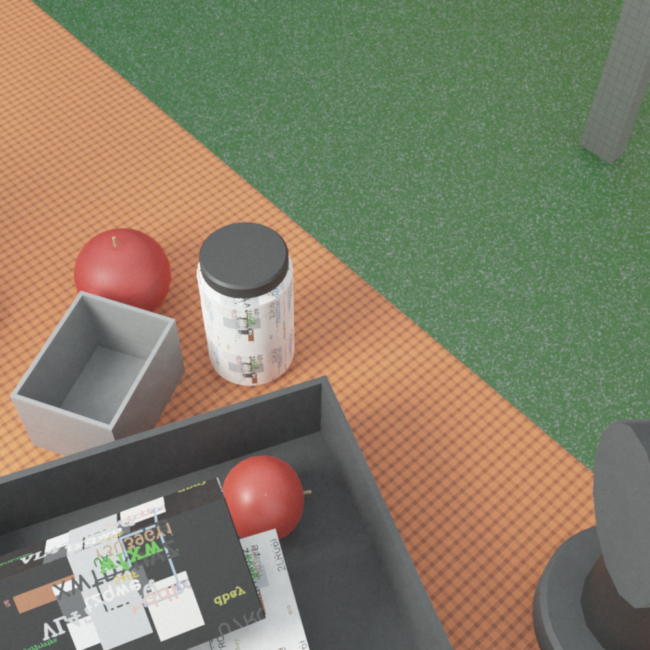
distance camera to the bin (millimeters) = 780
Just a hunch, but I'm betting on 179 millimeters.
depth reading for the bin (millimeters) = 780
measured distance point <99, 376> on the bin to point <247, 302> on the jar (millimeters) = 175
